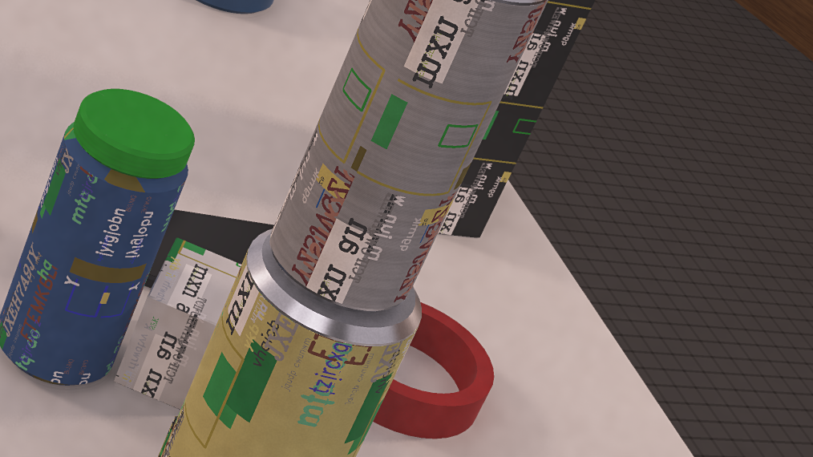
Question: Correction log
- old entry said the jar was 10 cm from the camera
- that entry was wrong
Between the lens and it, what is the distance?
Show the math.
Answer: Real span ≈ 6.2 cm
Opposite edges: (36, 215), (153, 260)
Span in the image = √((153 − 36)² + (260 − 215)²) = 125 px
Focal length ≈ 2050 px
Distance from the camera = focal length × real span / span in the image = 2050 × 6.2 / 125 = 101.7 cm
